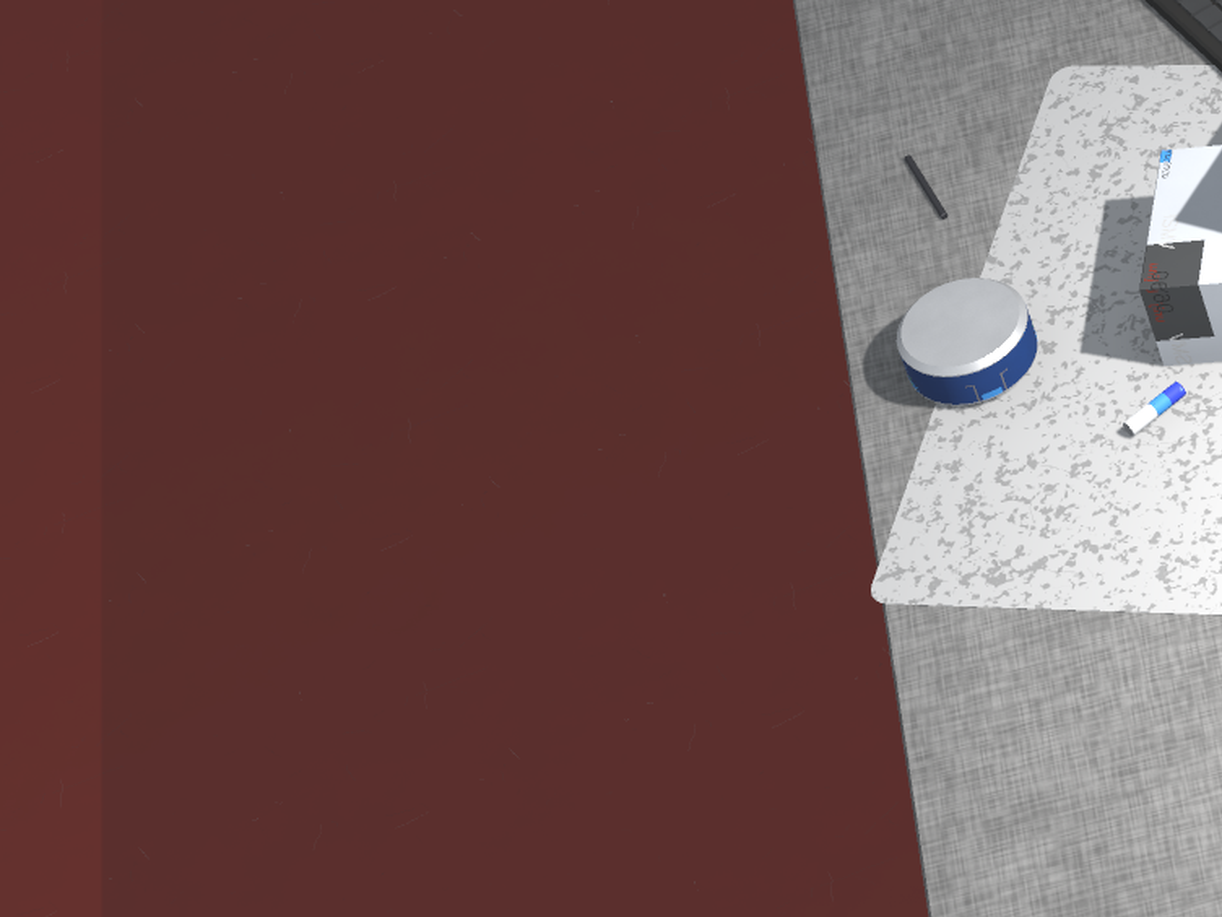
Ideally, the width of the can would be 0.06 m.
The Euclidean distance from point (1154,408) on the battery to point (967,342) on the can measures 0.13 m.
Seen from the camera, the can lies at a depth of 3.13 m.
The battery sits 3.09 m from the camera.
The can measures 0.08 m across.
